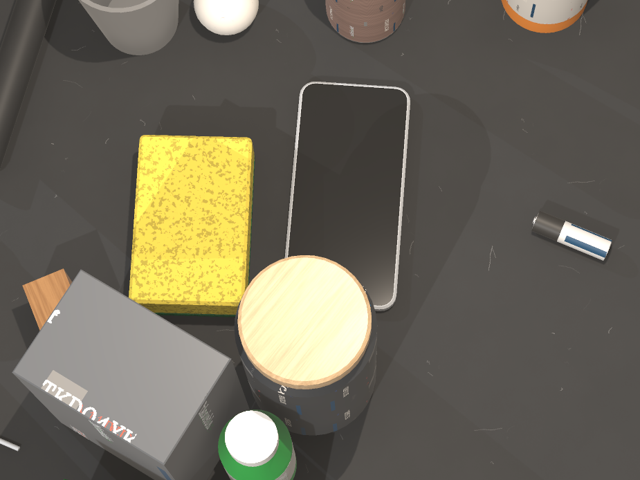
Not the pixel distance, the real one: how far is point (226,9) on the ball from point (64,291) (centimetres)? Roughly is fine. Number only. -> 21
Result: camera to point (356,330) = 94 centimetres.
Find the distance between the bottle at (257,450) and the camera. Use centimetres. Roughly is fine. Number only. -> 97
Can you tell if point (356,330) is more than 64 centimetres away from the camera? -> Yes.
